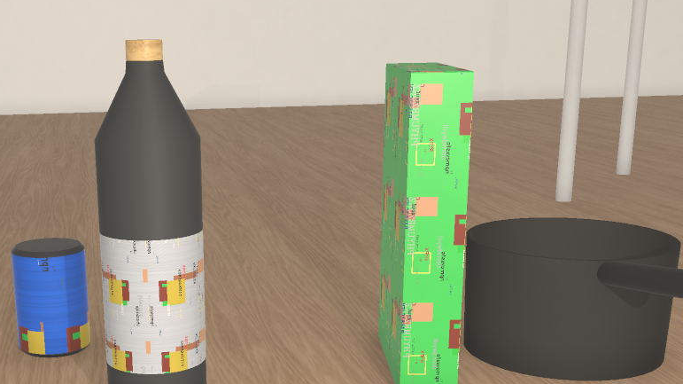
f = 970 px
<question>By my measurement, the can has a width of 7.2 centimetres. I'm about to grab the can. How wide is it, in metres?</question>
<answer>0.072m</answer>
